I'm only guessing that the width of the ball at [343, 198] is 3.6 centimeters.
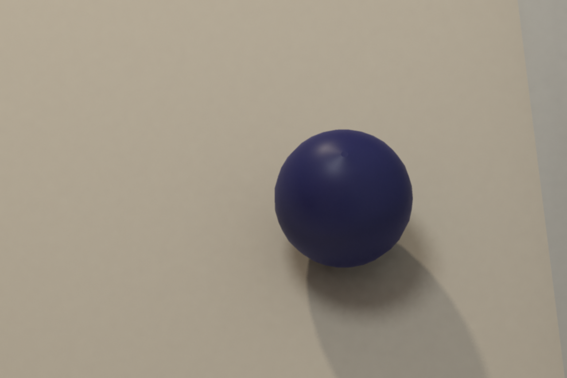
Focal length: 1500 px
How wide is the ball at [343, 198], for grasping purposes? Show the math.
Depth ≈ 50.5 cm
Edge pixels: (274, 198), (412, 198)
Span in the image = 412 - 274 = 138 px
True span = depth · span in the image / focal length = 50.5 · 138 / 1500 = 4.6 cm
